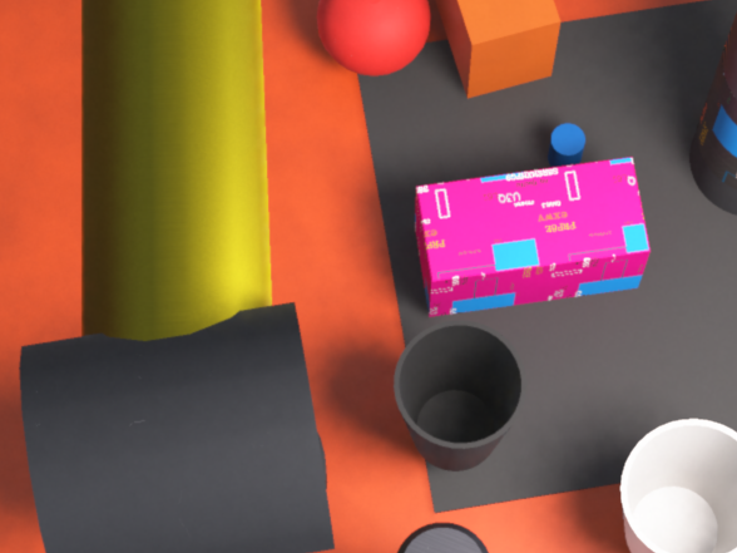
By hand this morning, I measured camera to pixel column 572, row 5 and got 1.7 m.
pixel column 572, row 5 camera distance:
1.7 m
